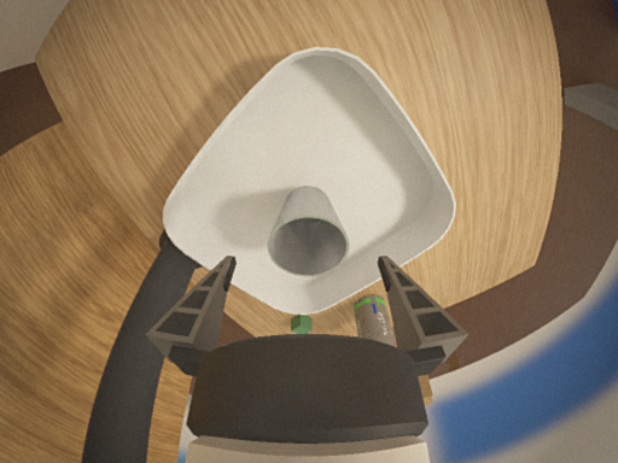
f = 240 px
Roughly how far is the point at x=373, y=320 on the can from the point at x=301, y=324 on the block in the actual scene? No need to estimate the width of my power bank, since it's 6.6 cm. 14.9 cm
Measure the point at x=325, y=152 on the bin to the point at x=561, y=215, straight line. 240.5 cm
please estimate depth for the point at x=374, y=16 18 cm
